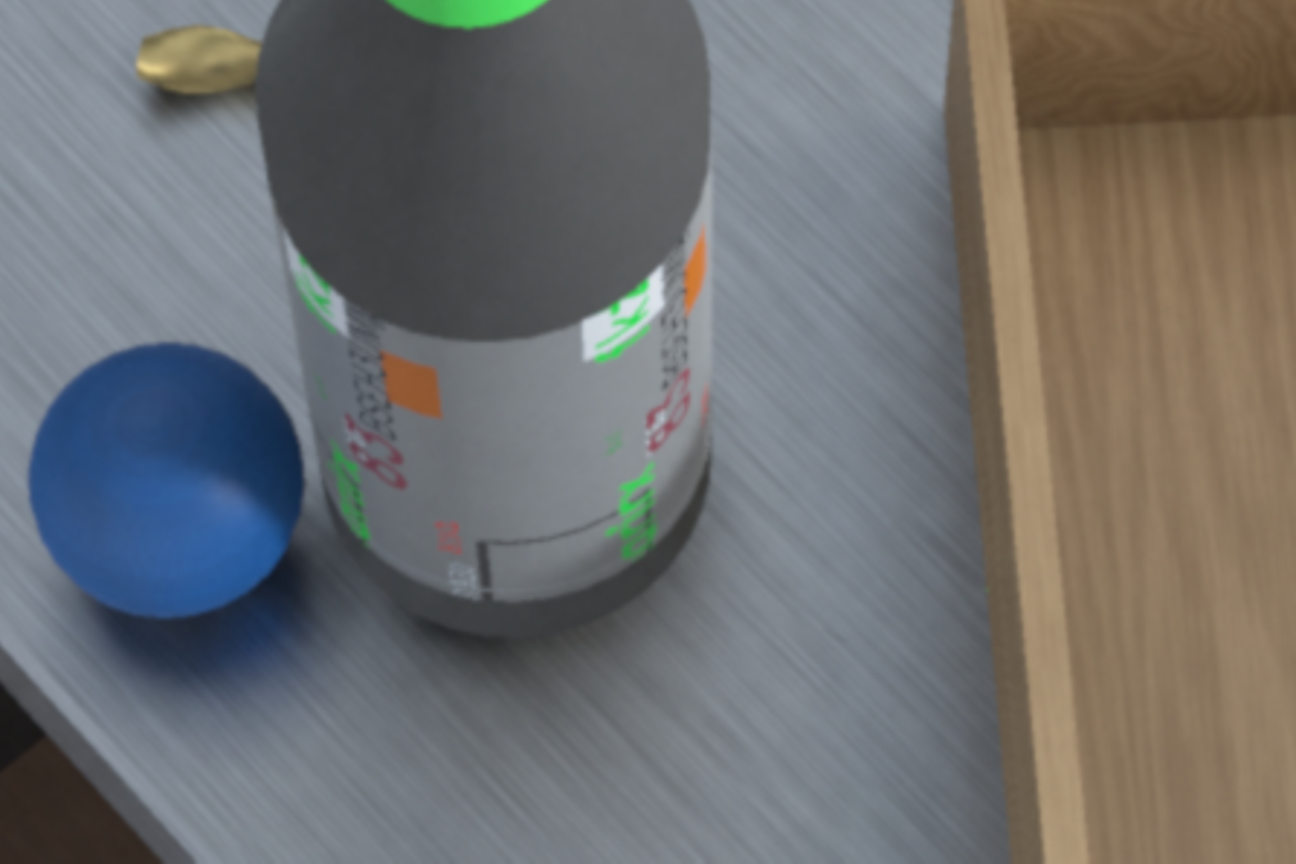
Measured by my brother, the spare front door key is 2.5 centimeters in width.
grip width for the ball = 4.2 centimeters
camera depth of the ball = 72 centimeters
